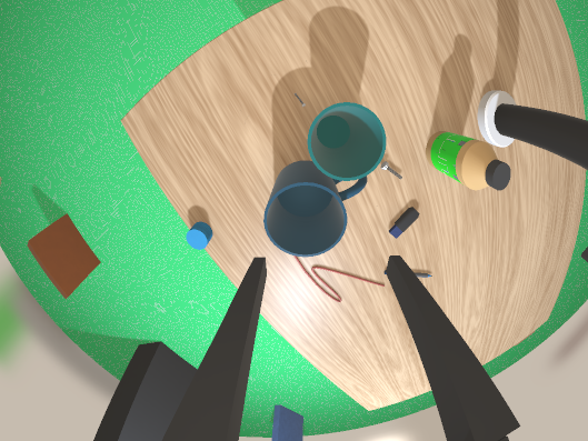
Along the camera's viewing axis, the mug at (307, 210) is 329 mm out.
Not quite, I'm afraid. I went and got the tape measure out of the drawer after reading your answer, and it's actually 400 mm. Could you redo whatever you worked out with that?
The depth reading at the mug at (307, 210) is 400 mm.
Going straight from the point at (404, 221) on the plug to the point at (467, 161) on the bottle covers 171 mm.
